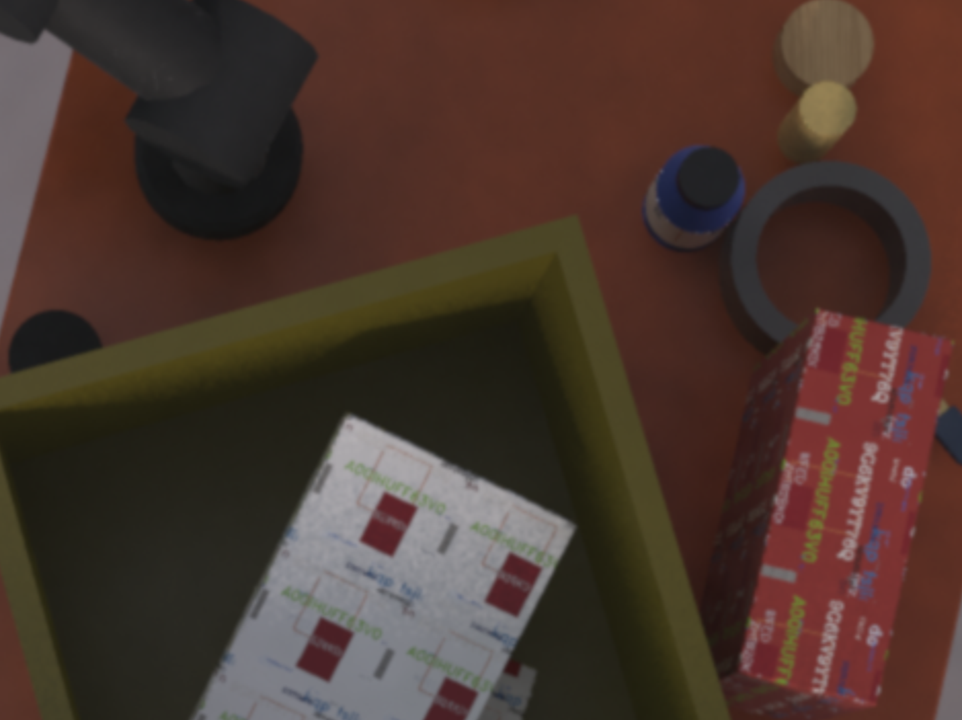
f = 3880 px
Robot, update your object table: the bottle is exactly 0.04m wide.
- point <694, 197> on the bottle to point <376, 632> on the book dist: 0.26m
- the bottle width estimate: 0.04m
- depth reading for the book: 1.77m
